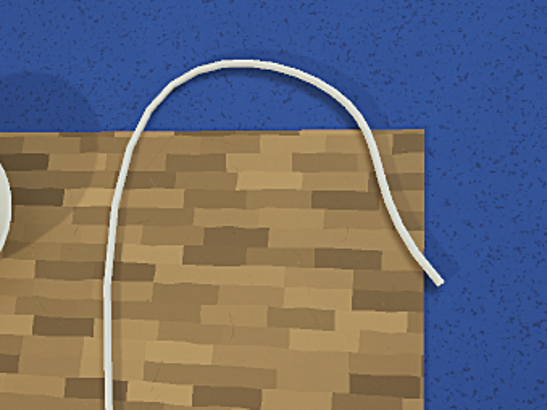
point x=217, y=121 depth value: 489 millimetres.
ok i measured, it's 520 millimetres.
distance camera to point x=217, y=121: 520 millimetres.
